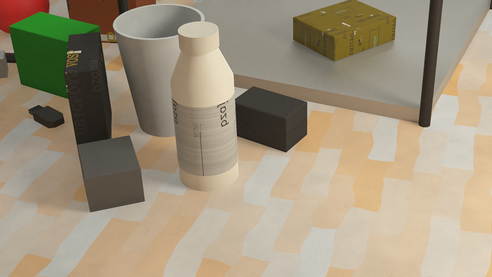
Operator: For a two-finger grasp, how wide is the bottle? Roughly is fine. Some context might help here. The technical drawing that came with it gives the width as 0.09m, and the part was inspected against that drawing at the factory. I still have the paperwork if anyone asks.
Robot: The span of the bottle from edge to edge is 0.09m.
